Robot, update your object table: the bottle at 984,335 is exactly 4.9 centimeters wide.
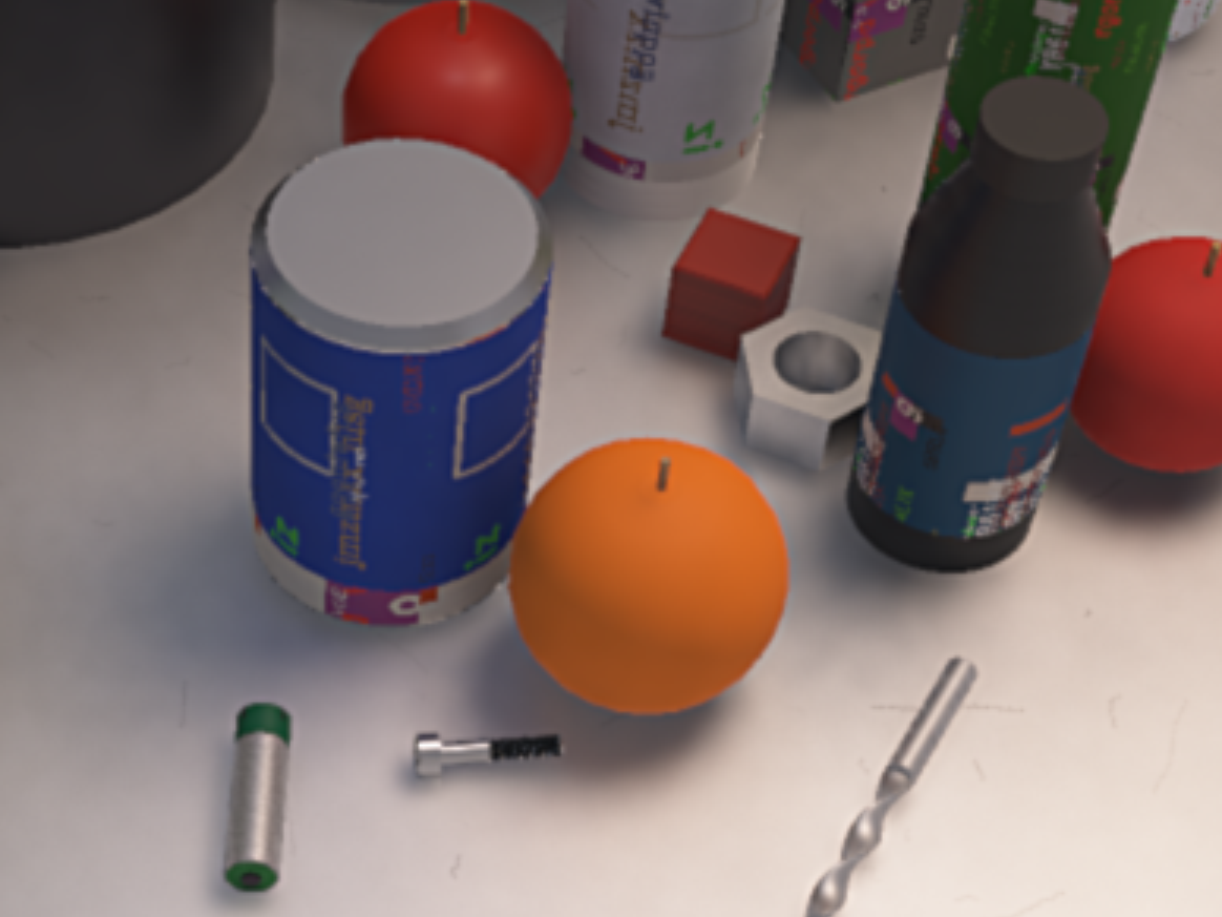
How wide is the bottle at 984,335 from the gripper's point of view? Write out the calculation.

Real size = 4.9 cm (from the question)
No estimate is needed, so the answer is 4.9 cm.
